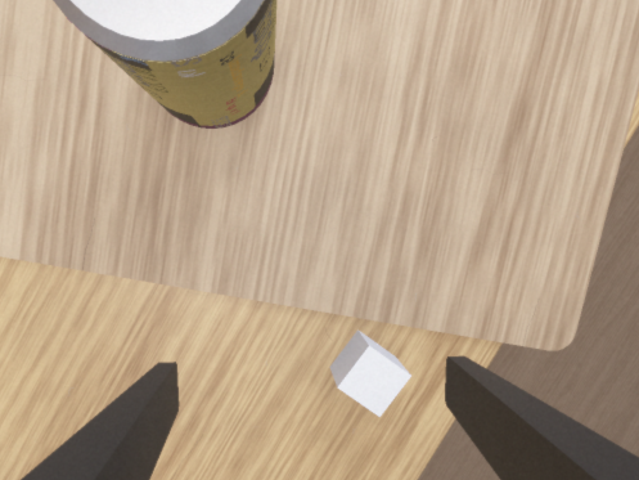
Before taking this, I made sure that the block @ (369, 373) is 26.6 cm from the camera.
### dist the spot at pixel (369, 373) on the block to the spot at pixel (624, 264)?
133.5 cm

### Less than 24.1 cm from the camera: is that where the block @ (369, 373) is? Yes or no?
No

